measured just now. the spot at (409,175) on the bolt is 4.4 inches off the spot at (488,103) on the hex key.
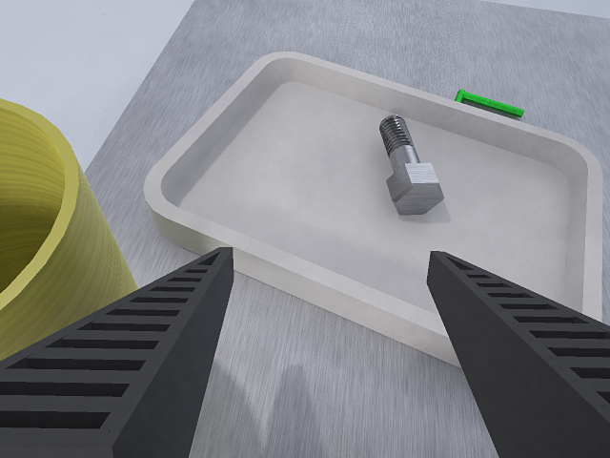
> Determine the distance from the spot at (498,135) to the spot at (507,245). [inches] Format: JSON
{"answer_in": 2.7}
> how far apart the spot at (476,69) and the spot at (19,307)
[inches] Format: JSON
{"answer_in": 11.7}
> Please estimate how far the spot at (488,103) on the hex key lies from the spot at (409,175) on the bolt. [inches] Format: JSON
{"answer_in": 4.4}
